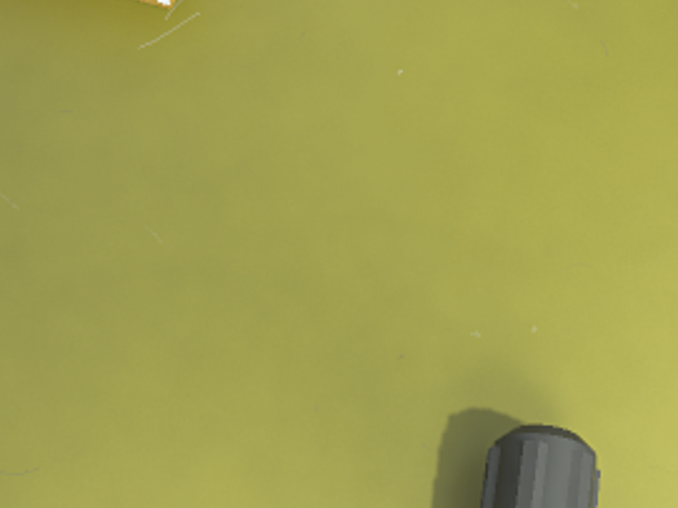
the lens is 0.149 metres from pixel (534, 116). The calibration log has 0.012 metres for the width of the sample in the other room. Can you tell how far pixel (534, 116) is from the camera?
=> 0.149 metres
